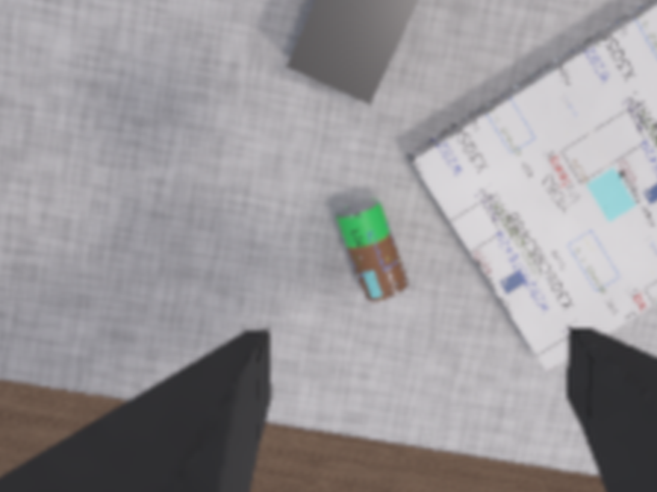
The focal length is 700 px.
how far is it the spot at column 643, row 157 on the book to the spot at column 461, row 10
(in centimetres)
about 12.6 cm
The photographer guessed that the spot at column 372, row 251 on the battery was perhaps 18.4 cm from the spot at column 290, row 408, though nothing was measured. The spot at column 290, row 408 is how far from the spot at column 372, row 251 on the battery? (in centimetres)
about 11.6 cm
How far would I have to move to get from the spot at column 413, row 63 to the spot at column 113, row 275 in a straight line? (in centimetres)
about 20.7 cm
